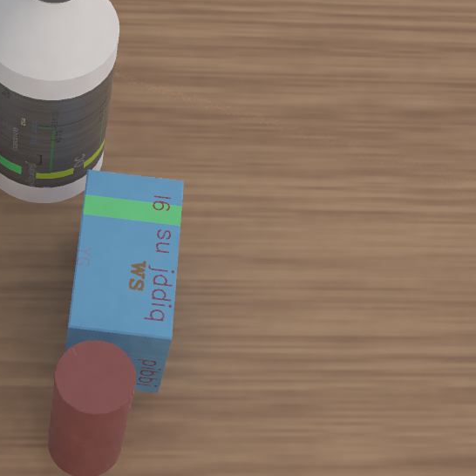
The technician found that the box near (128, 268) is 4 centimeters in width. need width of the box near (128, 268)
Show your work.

True size = 4.0 cm, as given
Answer: 4.0 cm
